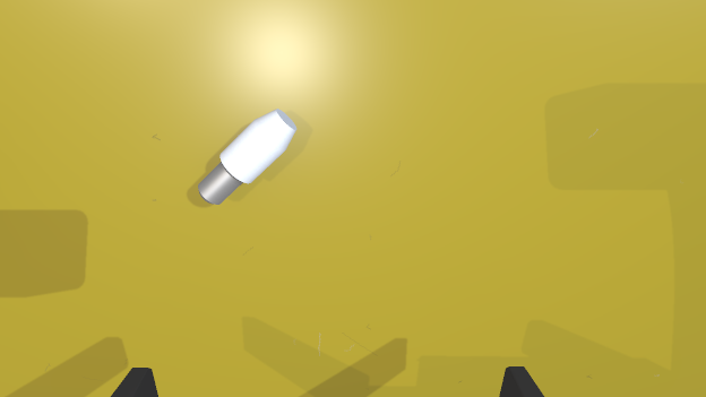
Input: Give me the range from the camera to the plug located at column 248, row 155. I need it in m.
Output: 0.119 m.
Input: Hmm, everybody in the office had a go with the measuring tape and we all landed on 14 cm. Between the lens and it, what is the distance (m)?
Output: 0.14 m.
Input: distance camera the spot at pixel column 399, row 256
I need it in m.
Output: 0.172 m.
